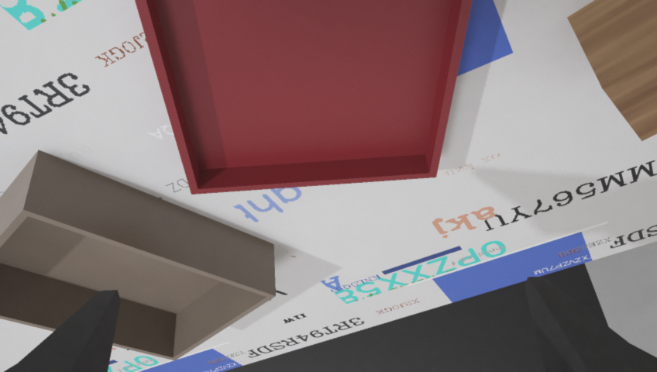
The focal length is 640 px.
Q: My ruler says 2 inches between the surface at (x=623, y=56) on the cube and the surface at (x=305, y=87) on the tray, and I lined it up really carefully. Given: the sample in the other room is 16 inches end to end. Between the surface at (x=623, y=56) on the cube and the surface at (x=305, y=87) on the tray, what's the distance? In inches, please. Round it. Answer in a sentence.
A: In the real scene, the surface at (x=623, y=56) on the cube and the surface at (x=305, y=87) on the tray are separated by 2 inches, point to point.
